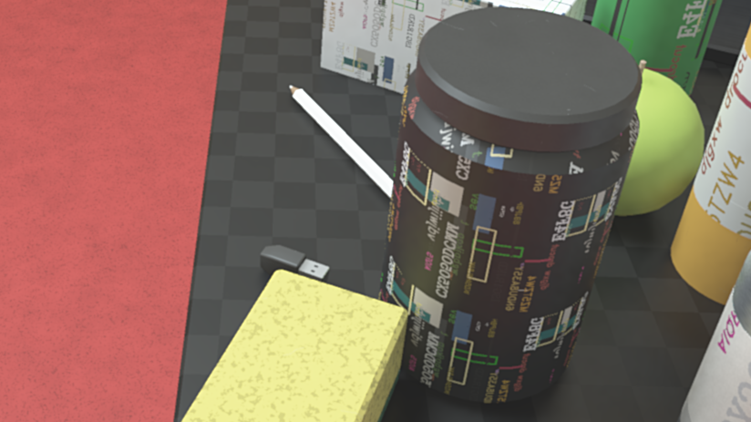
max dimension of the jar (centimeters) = 15
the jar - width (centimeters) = 8
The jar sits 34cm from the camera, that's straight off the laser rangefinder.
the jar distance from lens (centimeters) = 34
